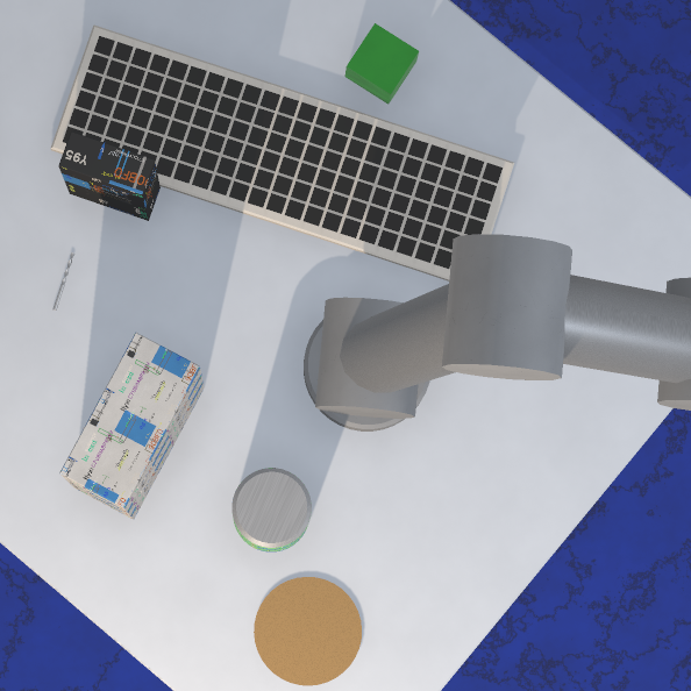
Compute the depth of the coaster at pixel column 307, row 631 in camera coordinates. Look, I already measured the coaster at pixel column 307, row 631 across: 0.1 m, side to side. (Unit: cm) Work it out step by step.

Actual span = 10.0 cm (as stated)
Endpoints: (269, 593), (346, 669)
Apparent span = √((346 - 269)² + (669 - 593)²) = 108 px
Focal length ≈ 2950 px
Distance = focal length · actual span / apparent span = 2950 · 10.0 / 108 = 273.1 cm
